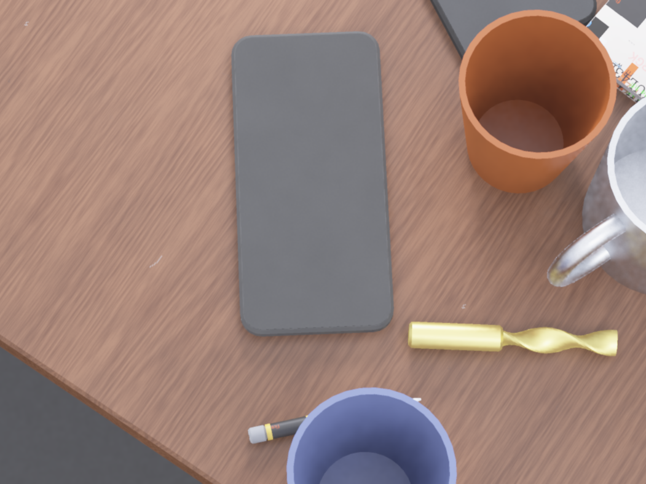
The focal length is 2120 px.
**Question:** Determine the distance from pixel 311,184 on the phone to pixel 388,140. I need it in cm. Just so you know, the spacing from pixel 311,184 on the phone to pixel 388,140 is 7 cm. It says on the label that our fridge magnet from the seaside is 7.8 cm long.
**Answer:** 7 cm.

